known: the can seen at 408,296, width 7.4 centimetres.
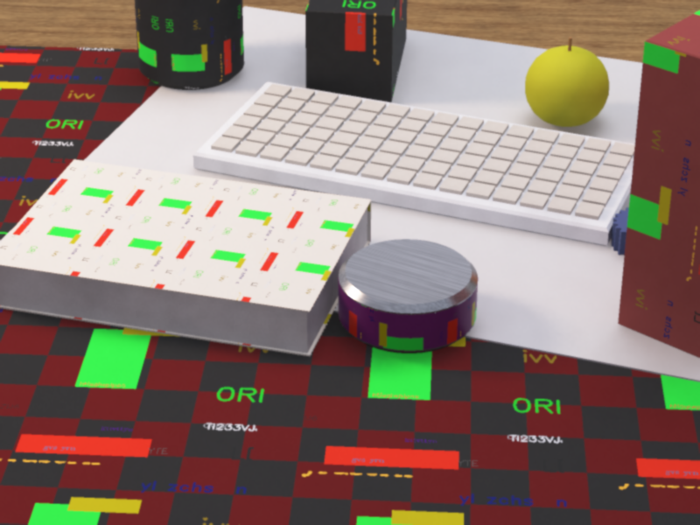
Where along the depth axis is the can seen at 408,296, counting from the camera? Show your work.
Physical size ~ 7.4 cm (your figure)
Edges: (339, 296), (477, 296)
Size in pixels = 477 - 339 = 138 px
Focal length ~ 1790 px
Distance from the camera = focal length * physical size / size in pixels = 1790 * 7.4 / 138 = 96.0 cm
